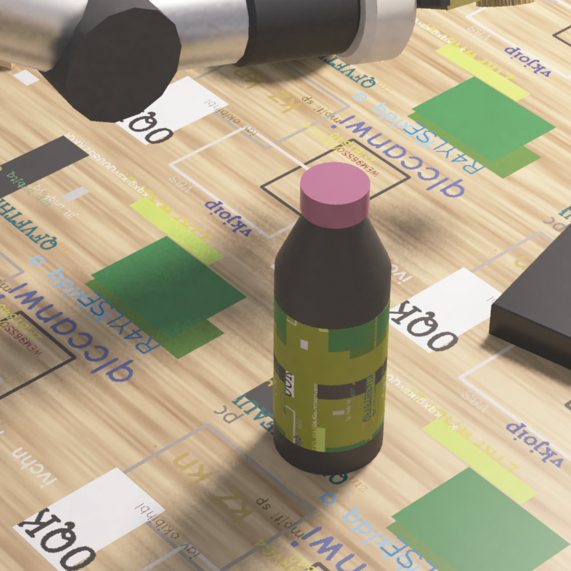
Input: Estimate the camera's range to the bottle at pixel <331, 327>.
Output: Roughly 0.99 m.
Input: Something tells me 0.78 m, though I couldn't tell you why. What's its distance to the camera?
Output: Roughly 0.99 m.
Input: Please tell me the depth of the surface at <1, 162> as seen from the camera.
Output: Roughly 1.229 m.
